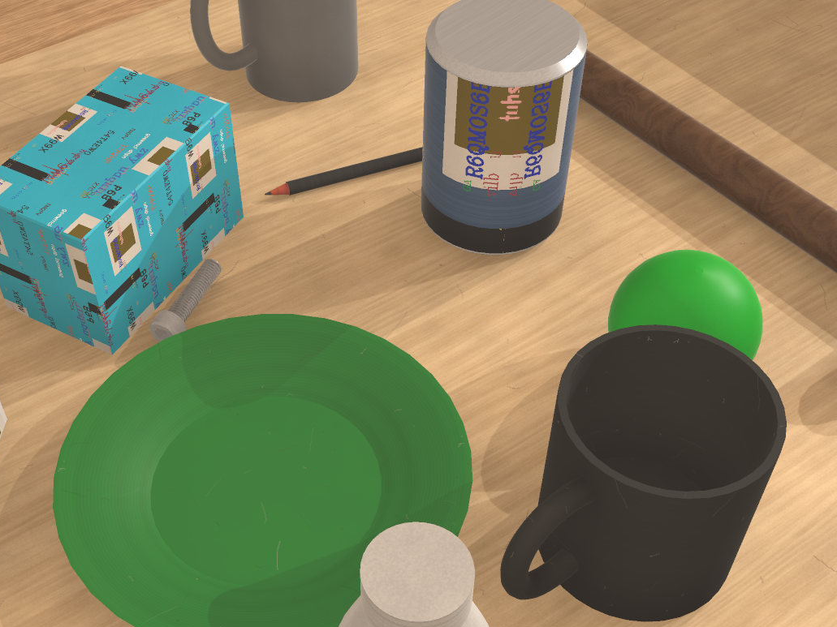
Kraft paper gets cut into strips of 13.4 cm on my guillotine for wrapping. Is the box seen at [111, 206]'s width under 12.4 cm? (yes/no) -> Yes.
